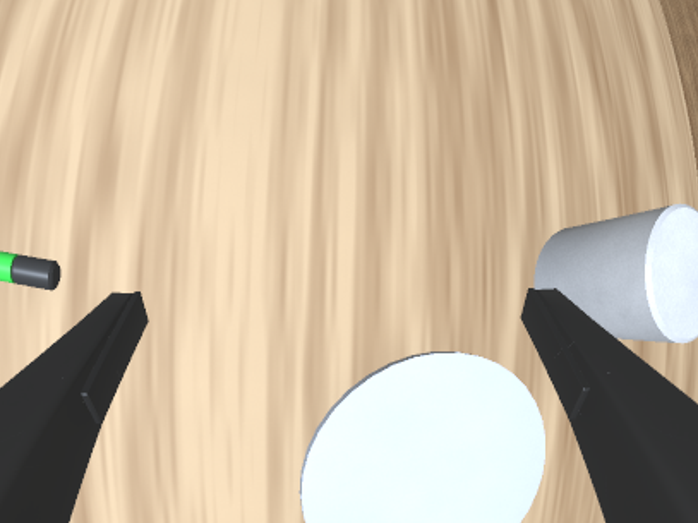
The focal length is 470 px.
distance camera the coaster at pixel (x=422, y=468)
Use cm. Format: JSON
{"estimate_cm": 15.2}
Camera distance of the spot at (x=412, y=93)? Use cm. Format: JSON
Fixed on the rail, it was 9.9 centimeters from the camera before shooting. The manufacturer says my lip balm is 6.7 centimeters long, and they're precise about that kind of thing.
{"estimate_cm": 9.9}
